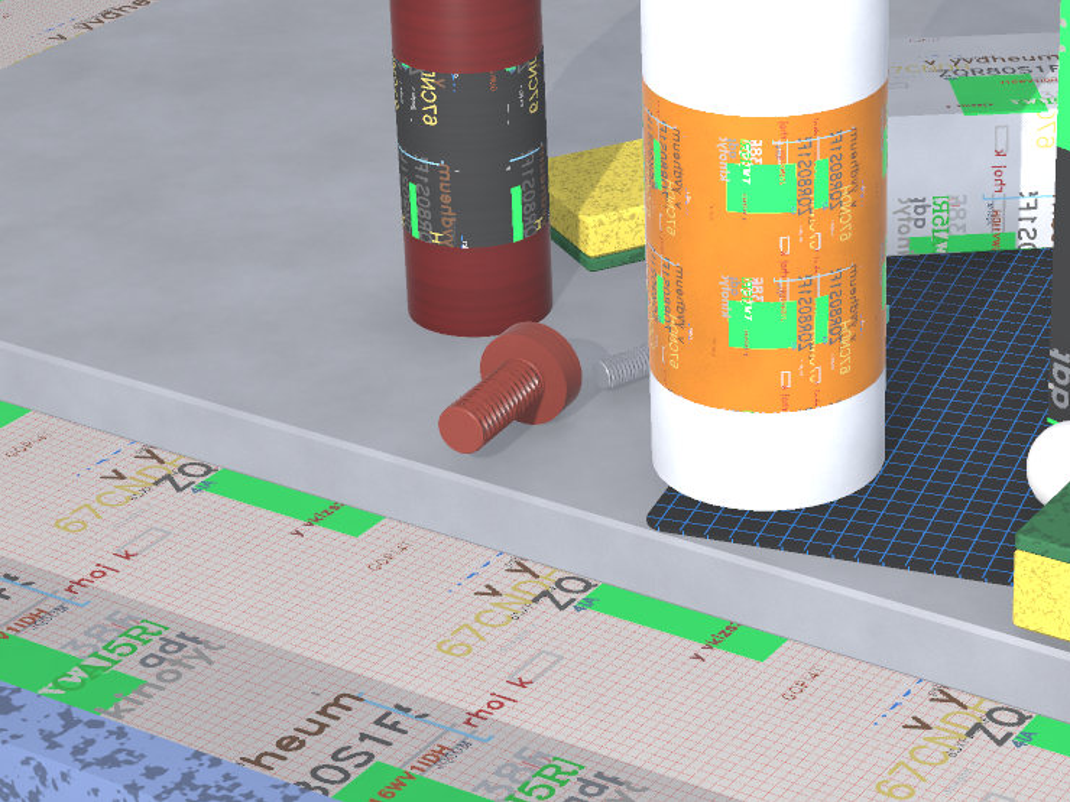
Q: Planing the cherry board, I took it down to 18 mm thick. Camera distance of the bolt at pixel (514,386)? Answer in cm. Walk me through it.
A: Actual size ≈ 3.2 cm
Edges: (480, 365), (538, 424)
Apparent size = sqrt((538 - 480)^2 + (424 - 365)^2) = 83 px
Focal length ≈ 3150 px
Distance from the camera = focal length * actual size / apparent size = 3150 * 3.2 / 83 = 121.4 cm
